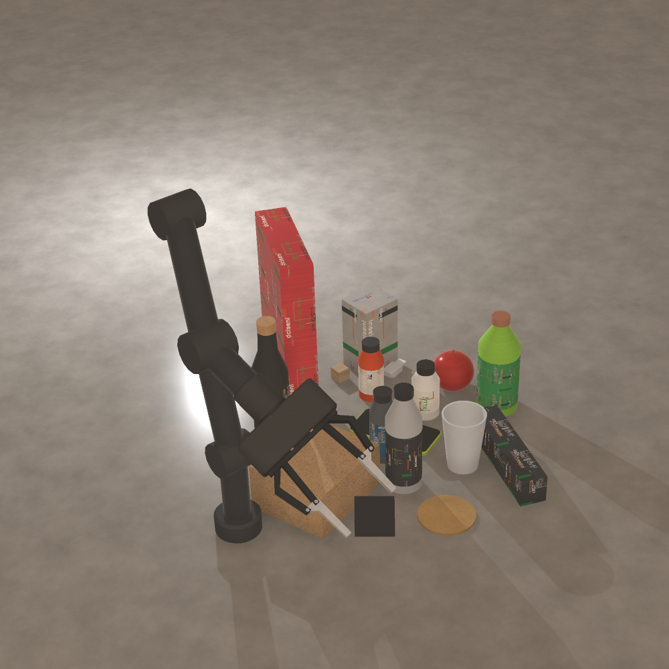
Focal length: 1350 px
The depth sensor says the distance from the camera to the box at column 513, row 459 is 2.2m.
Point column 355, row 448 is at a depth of 1.8m.
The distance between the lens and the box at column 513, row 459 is 2.2m.
